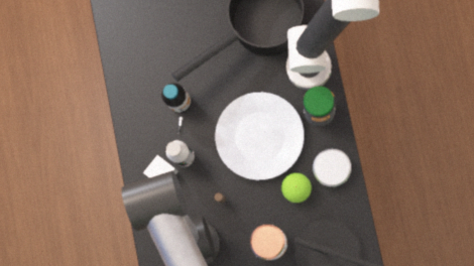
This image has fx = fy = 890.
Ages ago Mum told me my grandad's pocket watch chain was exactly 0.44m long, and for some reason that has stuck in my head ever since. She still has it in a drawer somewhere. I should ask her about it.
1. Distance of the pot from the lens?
2.07m.
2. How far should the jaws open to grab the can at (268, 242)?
0.08m.
